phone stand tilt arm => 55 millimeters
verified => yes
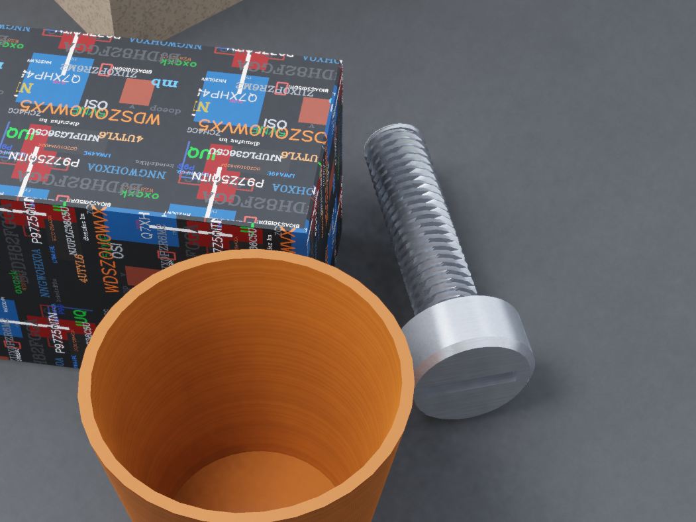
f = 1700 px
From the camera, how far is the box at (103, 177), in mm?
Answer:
450 millimeters
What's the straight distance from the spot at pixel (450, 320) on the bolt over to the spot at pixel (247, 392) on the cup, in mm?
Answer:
59 millimeters
